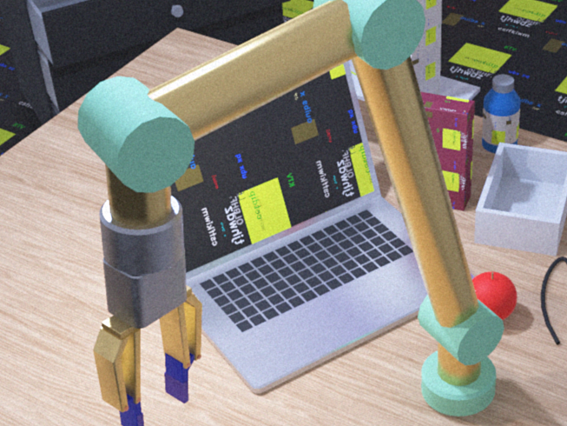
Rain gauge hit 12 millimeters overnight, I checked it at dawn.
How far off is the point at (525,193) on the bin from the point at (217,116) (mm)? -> 815 millimeters.
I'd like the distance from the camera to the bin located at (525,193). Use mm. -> 1650 millimeters.
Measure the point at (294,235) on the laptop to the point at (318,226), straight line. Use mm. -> 36 millimeters.
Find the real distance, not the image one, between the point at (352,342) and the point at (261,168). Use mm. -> 278 millimeters.
